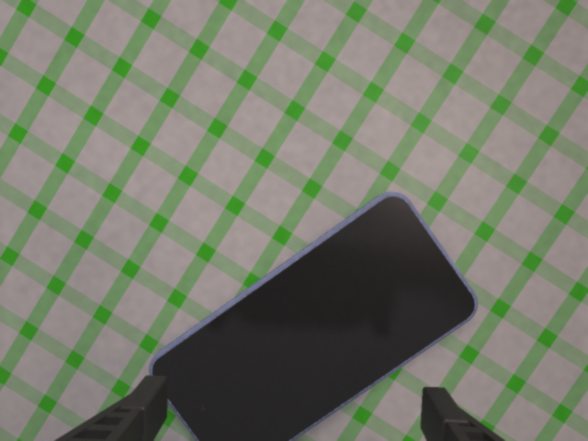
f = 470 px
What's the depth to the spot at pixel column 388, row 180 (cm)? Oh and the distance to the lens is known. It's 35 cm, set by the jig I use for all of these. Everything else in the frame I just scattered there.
35

